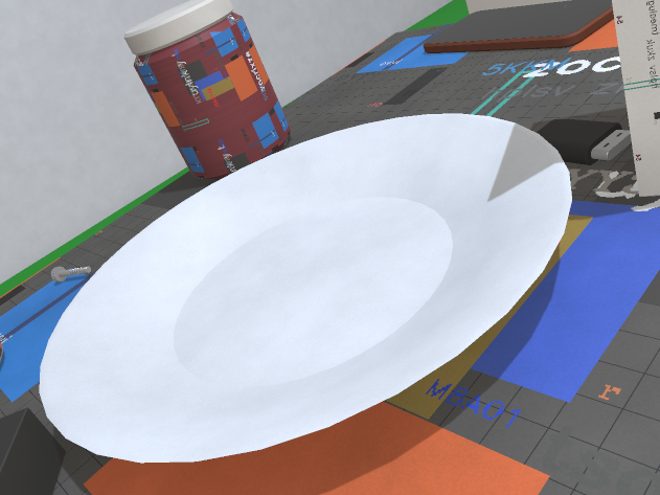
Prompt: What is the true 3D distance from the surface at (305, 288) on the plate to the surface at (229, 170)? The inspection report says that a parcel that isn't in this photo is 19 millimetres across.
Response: about 181 millimetres

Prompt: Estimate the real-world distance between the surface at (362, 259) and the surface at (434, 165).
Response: about 66 millimetres

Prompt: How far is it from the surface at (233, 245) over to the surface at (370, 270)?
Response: about 96 millimetres

